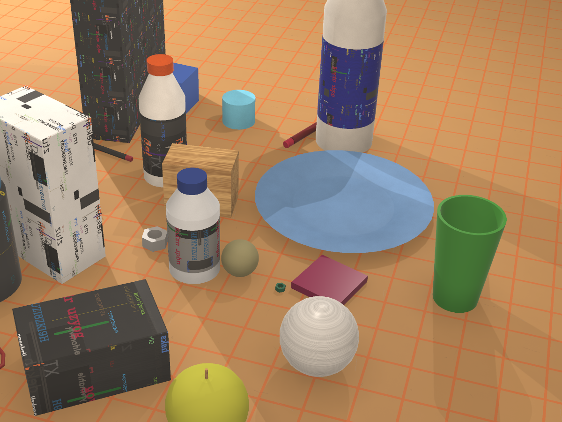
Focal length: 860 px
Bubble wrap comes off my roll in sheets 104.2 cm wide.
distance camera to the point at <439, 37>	143.8 cm.
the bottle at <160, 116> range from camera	99.6 cm.
